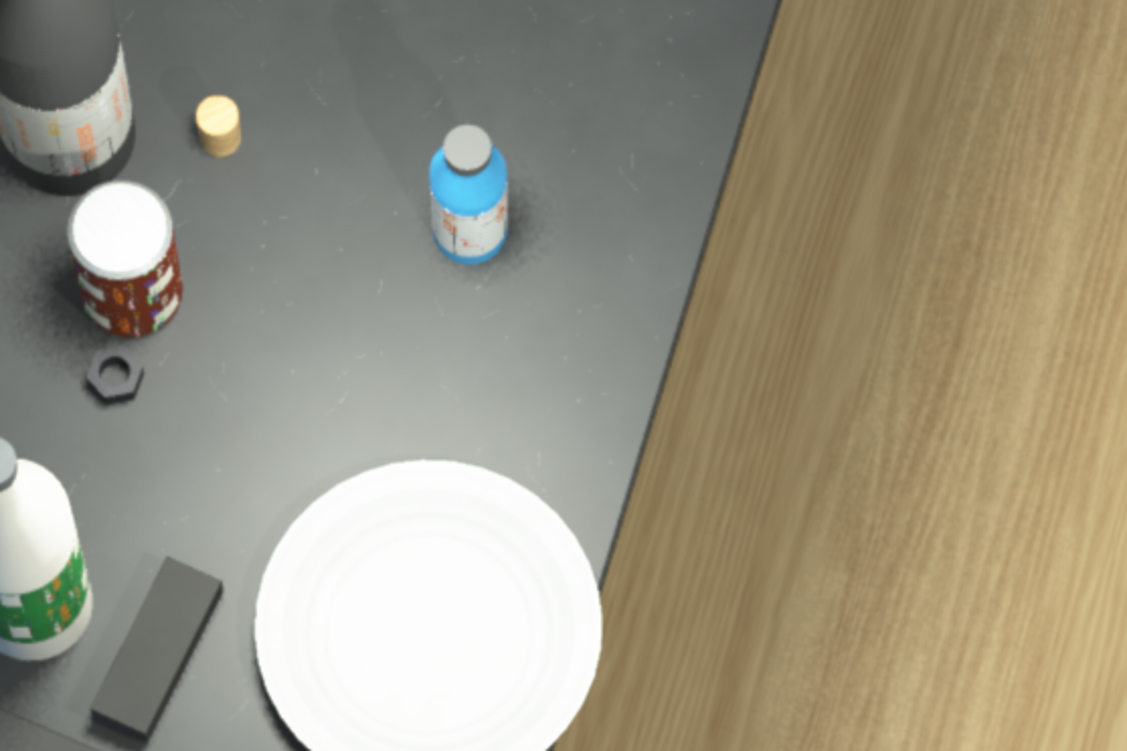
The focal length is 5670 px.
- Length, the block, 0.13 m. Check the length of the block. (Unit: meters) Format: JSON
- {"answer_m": 0.13}
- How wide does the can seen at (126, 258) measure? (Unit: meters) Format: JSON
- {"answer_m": 0.07}
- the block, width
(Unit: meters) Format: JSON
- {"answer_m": 0.05}
